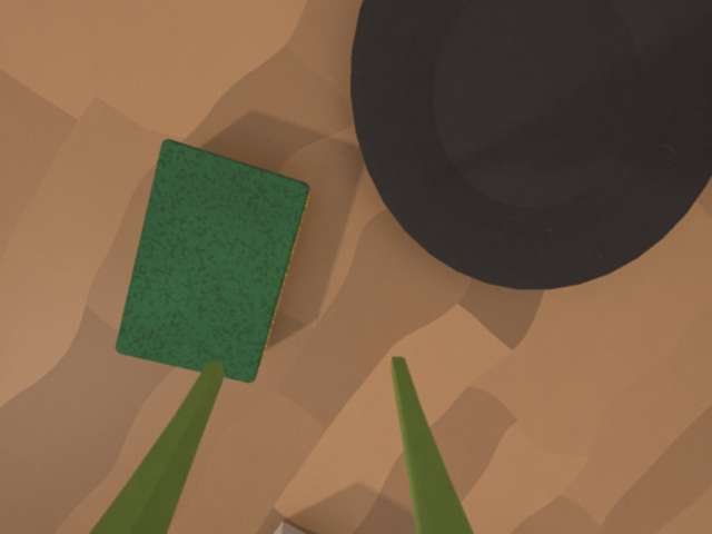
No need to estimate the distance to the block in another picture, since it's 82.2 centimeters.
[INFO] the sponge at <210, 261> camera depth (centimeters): 15.2
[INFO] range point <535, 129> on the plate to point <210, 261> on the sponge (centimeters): 17.2
